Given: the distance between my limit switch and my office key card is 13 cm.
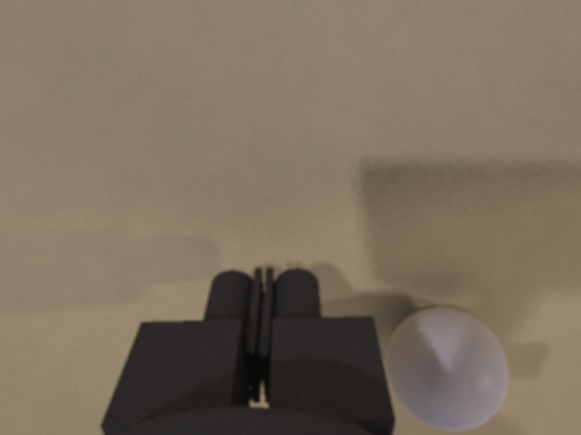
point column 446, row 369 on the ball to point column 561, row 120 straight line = 8 cm
